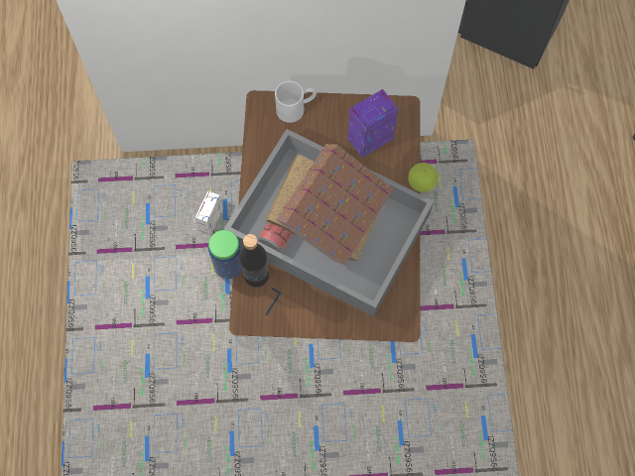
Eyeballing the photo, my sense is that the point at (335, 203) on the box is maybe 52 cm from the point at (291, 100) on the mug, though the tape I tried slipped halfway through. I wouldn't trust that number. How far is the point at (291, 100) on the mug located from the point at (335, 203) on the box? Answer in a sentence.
It's about 41 cm.
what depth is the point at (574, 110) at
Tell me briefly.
Around 319 cm.
